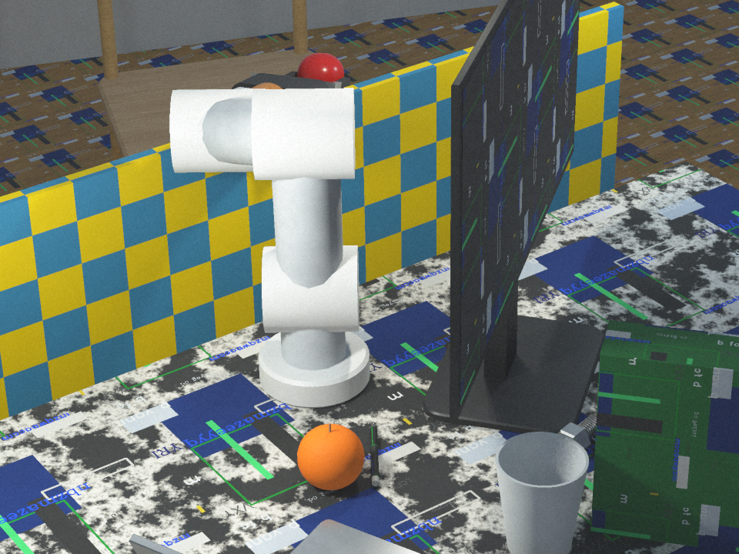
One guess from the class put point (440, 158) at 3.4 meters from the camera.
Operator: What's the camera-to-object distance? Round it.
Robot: about 2.6 meters
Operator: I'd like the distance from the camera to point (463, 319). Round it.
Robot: about 1.9 meters
